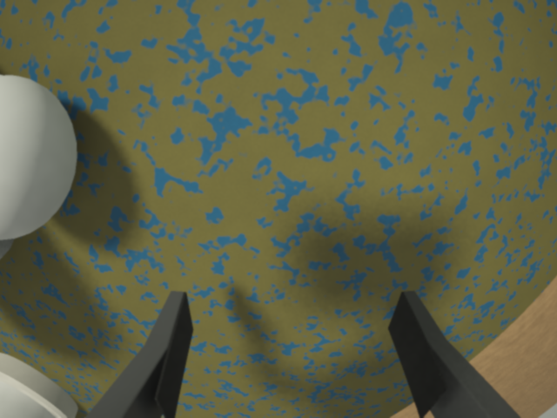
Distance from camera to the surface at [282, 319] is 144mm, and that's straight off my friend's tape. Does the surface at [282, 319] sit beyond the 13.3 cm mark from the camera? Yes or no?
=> yes
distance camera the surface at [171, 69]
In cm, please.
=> ~9.1 cm
